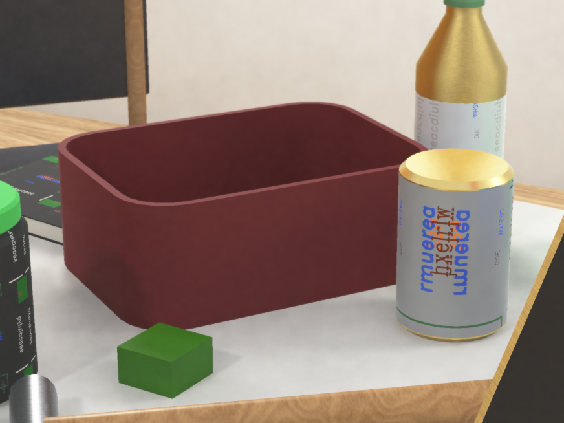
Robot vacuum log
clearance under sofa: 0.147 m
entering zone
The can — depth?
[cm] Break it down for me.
Physical size ≈ 7.3 cm
Opposite edges: (397, 242), (510, 248)
Size in the image = √((510 - 397)² + (248 - 242)²) = 113 px
Focal length ≈ 1590 px
Distance from the camera = focal length · physical size / size in the image = 1590 · 7.3 / 113 = 102.7 cm
